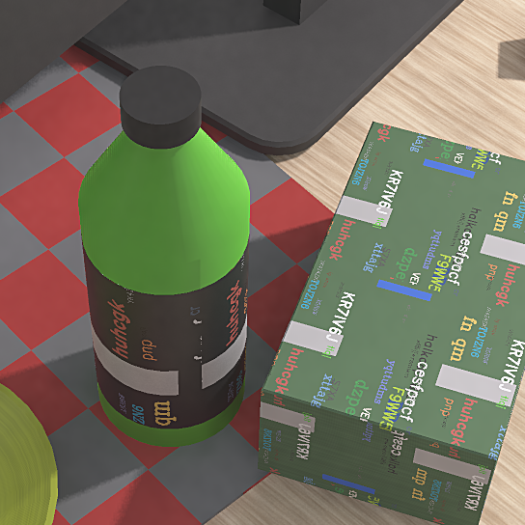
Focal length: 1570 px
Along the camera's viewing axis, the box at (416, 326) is 67 cm out.
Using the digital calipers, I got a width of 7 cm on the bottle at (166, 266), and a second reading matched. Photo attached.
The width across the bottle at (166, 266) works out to 7 cm.
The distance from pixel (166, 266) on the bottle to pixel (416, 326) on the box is 13 cm.
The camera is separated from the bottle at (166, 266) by 65 cm.
